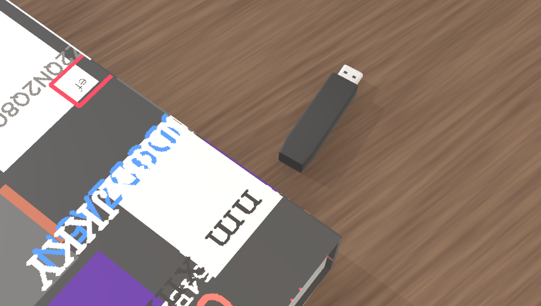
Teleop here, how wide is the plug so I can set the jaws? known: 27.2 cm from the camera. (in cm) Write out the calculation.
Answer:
Depth = 27.2 cm (as stated)
Edge pixels: (307, 108), (335, 126)
Size in the image = √((335 - 307)² + (126 - 108)²) = 33 px
Focal length ≈ 770 px
Real size = depth × size in the image / focal length = 27.2 × 33 / 770 = 1.2 cm
